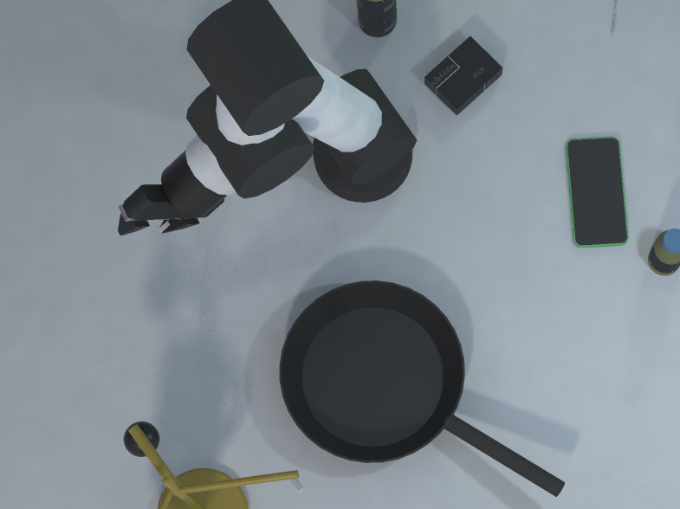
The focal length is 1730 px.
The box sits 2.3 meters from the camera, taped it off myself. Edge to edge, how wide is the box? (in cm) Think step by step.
Depth ≈ 230.0 cm (from the question)
Edge pixels: (439, 97), (488, 53)
Span in pixels = sqrt((488 - 439)^2 + (97 - 53)^2) = 66 px
Real span = depth * span in pixels / focal length = 230.0 * 66 / 1730 = 8.8 cm
